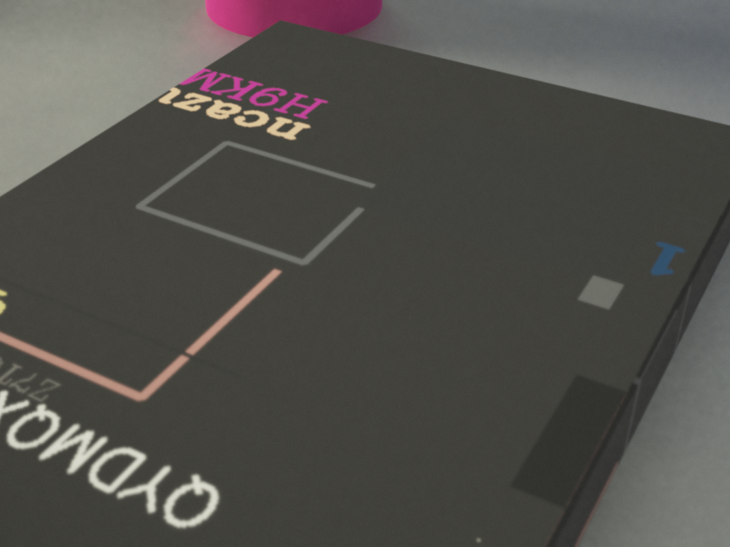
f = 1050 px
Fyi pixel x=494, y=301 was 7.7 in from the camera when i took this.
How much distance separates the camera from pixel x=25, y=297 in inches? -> Around 7.7 in
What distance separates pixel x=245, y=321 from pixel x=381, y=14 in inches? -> Around 7.5 in
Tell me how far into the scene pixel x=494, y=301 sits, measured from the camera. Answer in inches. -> 7.7 in
